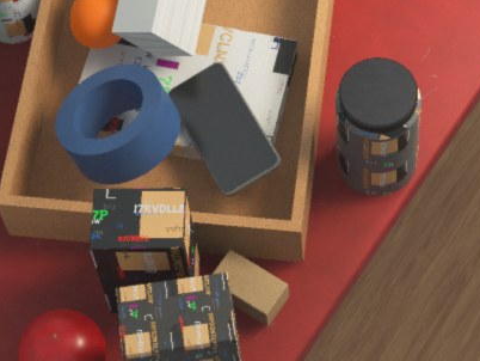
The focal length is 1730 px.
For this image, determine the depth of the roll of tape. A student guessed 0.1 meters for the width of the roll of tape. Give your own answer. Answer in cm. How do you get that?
True span ~ 11.1 cm
Edges: (71, 156), (166, 92)
Span in the image = sqrt((166 - 71)**2 + (156 - 92)**2) = 115 px
Depth = focal length * true span / span in the image = 1730 * 11.1 / 115 = 167.0 cm
